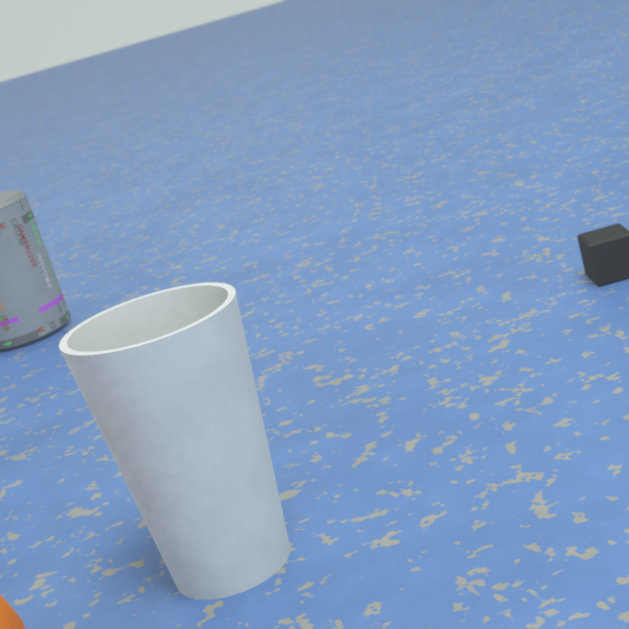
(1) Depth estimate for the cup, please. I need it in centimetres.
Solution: 44.9
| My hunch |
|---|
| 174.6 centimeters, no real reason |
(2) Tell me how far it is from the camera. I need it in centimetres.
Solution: 44.9
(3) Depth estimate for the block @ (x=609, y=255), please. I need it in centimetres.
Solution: 70.5
